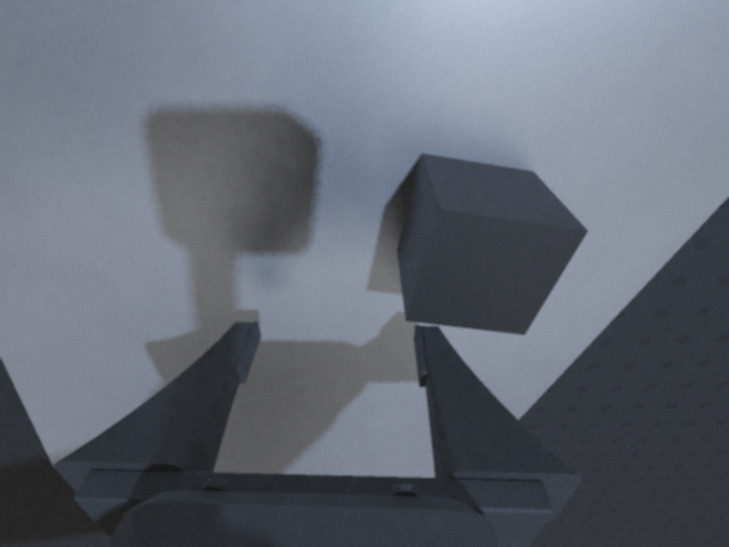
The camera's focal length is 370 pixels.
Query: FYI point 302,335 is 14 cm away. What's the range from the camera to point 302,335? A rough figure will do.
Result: 14 cm
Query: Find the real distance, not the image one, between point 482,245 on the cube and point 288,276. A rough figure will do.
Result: about 7 cm
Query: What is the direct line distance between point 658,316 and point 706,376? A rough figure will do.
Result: about 5 cm
